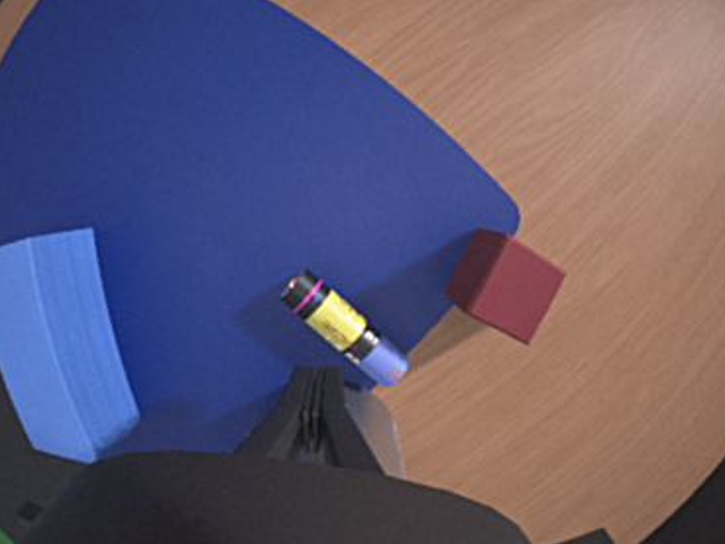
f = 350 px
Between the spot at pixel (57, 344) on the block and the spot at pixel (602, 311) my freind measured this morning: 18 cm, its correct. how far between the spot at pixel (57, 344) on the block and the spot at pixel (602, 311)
18 cm
